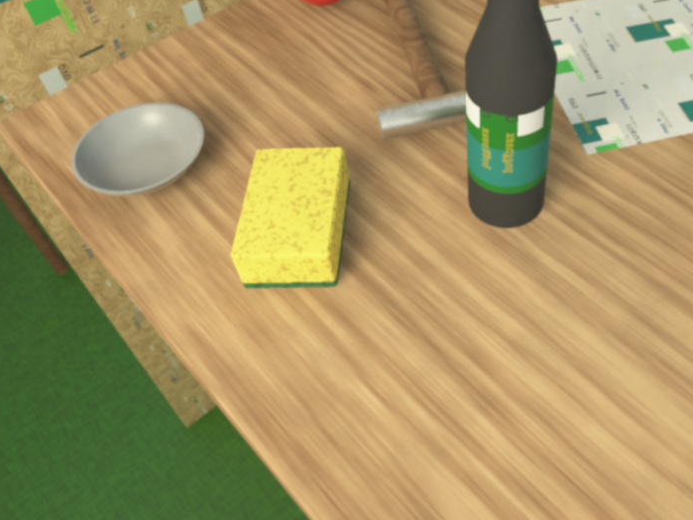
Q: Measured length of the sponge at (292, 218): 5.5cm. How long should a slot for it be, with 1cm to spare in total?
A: 6.5cm
